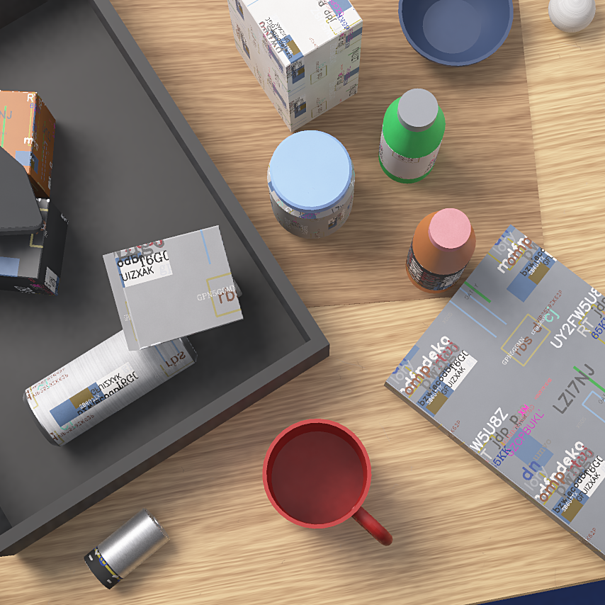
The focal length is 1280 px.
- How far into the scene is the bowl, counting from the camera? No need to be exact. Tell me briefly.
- Looks like 1.1 metres.
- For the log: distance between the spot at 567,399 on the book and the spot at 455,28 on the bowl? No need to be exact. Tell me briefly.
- approx 0.33 metres
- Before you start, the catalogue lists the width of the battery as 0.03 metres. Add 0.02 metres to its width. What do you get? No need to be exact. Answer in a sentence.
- Going by the figure you gave, it's 0.05 metres.
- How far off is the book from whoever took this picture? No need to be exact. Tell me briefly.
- Depth: 0.95 metres.
